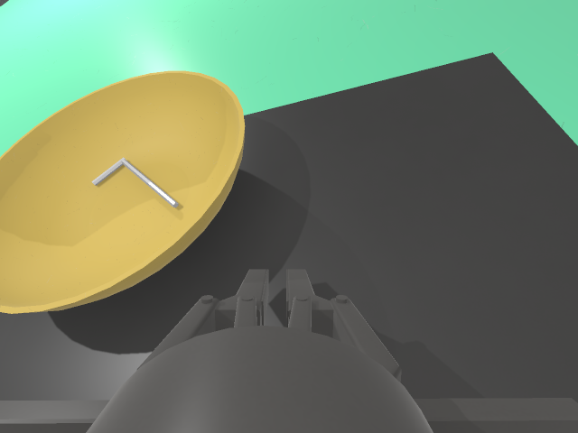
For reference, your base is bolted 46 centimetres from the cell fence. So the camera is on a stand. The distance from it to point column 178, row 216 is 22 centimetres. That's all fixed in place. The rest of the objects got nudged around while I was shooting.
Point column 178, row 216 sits 22 centimetres from the camera.
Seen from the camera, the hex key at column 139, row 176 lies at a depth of 24.6 centimetres.
